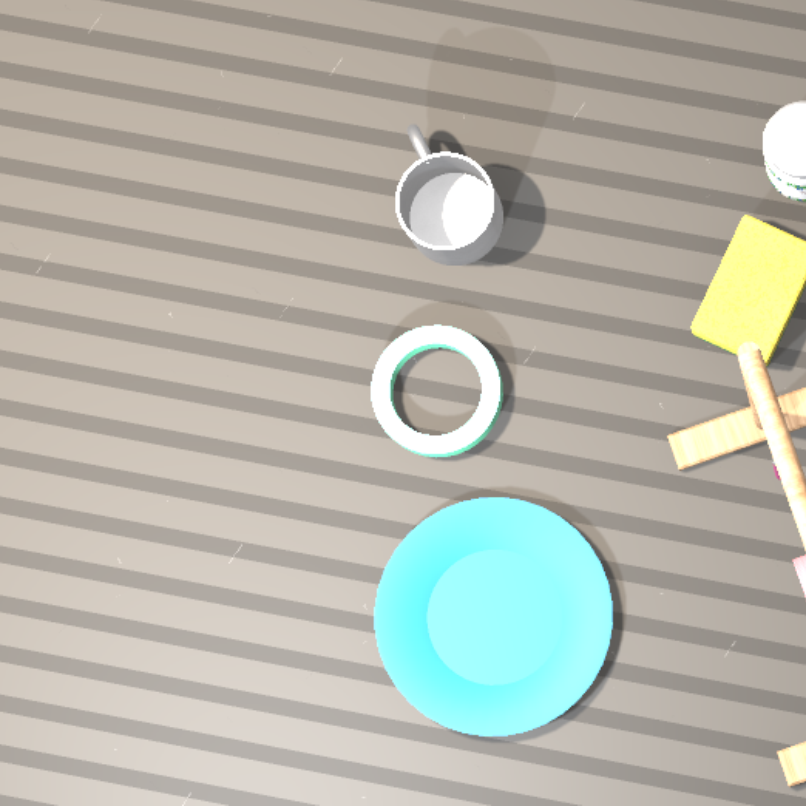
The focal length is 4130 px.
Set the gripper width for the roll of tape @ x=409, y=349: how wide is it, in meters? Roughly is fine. 0.1 m
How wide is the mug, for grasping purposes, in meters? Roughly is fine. 0.1 m
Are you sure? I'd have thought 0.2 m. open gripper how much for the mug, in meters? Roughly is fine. 0.1 m
